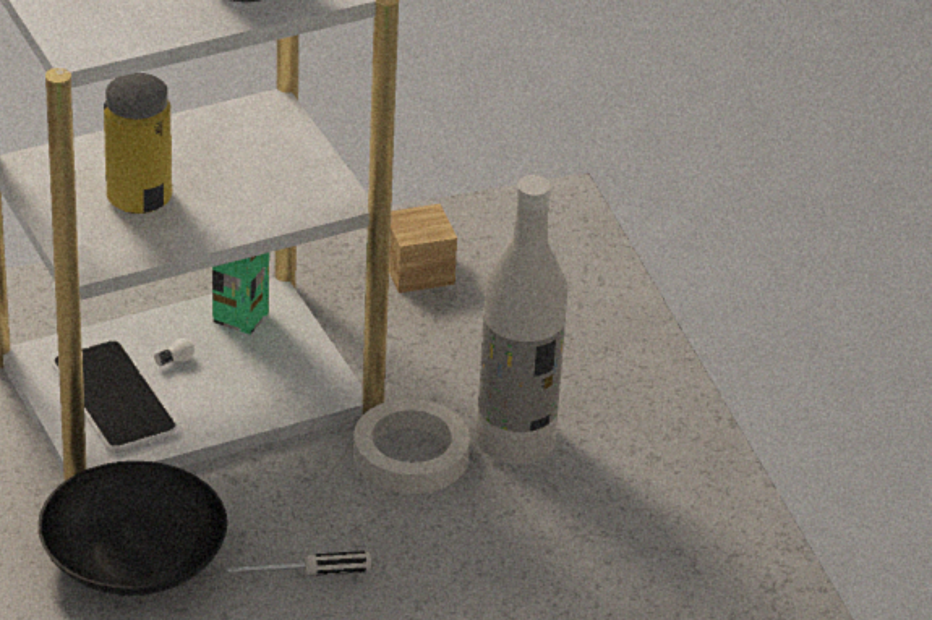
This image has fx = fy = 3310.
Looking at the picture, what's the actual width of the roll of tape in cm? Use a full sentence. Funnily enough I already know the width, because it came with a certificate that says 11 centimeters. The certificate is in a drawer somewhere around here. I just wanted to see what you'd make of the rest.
The span of the roll of tape from edge to edge is 11 cm.
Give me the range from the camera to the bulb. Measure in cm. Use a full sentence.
The distance between the lens and the bulb is 325 cm.
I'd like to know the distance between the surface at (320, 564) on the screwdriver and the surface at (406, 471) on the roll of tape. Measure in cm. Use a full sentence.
As the crow flies, the surface at (320, 564) on the screwdriver to the surface at (406, 471) on the roll of tape is 15 cm.
